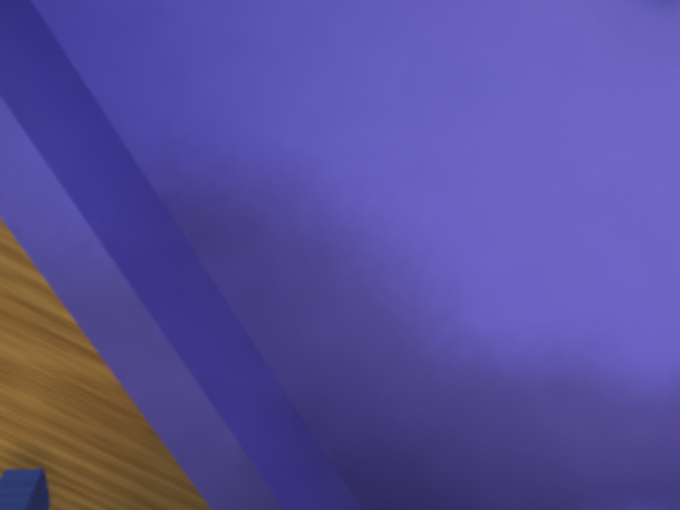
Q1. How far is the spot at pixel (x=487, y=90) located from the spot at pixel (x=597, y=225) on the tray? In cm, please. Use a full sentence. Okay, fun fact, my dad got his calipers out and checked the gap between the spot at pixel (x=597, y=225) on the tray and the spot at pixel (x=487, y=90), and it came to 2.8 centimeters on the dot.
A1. From the spot at pixel (x=597, y=225) on the tray to the spot at pixel (x=487, y=90) it is 2.8 centimeters.

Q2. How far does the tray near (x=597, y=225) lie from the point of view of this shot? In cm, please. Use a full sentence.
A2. The distance between the lens and the tray near (x=597, y=225) is 17.7 centimeters.

